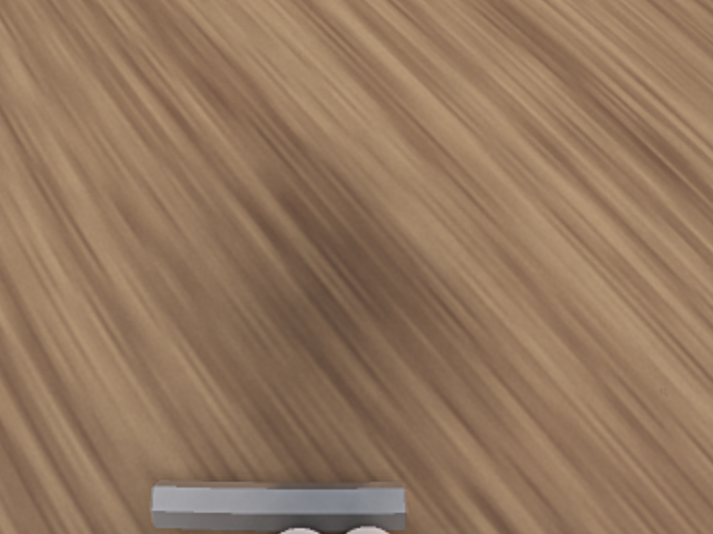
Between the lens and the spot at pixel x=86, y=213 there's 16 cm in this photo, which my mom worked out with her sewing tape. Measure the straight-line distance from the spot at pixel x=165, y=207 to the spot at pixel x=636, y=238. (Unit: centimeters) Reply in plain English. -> Straight line: 9.2 cm.
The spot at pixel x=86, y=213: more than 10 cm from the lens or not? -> Yes.
